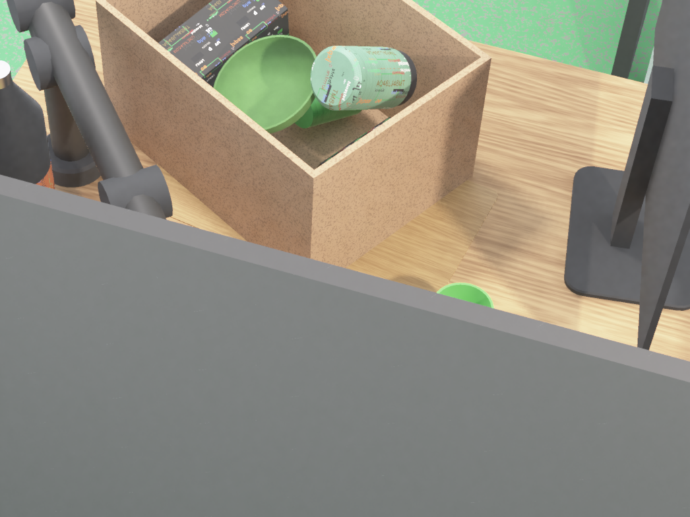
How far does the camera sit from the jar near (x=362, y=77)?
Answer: 186 cm
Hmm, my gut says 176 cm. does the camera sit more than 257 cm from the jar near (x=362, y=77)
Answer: Nope
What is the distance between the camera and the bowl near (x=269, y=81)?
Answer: 200 cm
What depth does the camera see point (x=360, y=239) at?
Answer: 198 cm
